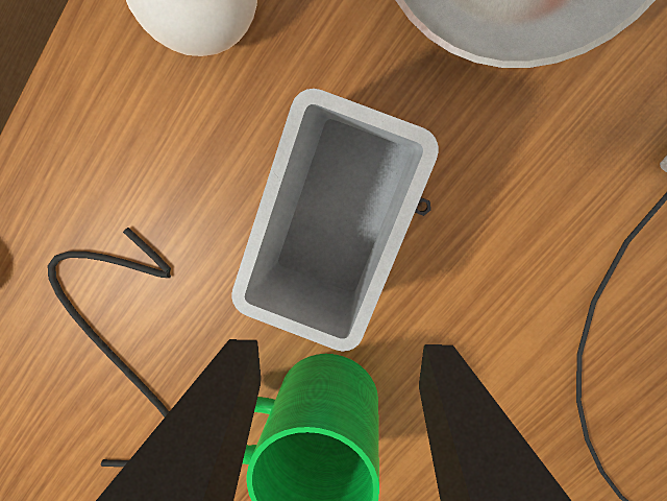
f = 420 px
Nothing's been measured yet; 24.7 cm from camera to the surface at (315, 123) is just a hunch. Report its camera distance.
21.9 cm

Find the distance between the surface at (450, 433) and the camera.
7.9 cm

